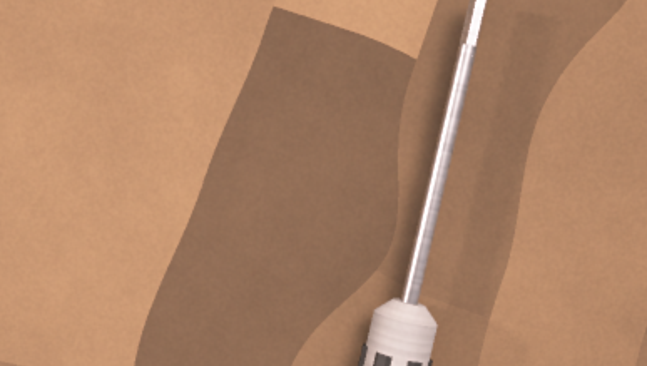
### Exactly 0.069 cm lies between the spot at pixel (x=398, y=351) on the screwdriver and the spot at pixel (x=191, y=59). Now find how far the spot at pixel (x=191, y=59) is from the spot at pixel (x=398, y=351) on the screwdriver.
It looks closer to 0.069 m, so I'd double-check that 0.069 cm.

